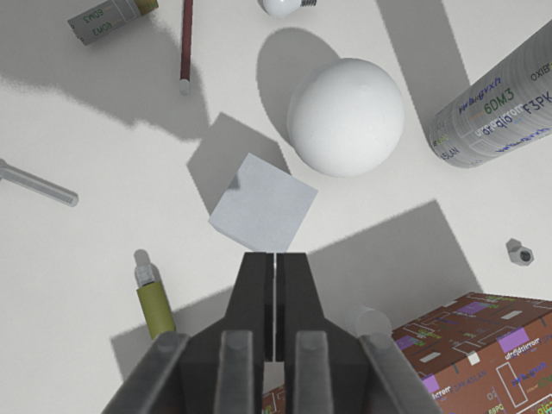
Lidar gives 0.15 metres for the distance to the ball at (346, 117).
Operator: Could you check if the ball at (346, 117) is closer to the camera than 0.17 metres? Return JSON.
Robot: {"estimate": true}
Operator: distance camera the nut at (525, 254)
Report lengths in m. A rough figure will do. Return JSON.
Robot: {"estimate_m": 0.21}
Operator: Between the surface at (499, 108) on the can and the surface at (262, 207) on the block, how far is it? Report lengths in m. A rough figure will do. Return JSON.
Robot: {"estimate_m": 0.13}
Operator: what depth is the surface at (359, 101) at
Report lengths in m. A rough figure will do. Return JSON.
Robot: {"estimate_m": 0.15}
